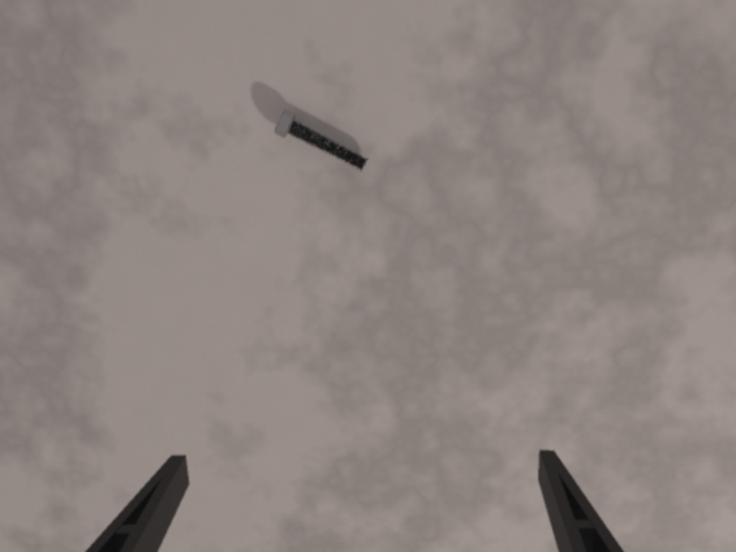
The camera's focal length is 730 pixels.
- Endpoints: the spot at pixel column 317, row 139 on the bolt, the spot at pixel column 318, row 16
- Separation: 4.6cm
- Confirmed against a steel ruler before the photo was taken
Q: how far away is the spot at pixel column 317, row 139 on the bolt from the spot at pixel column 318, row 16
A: 4.6cm
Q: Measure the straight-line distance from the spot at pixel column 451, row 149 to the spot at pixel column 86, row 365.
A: 18.3cm
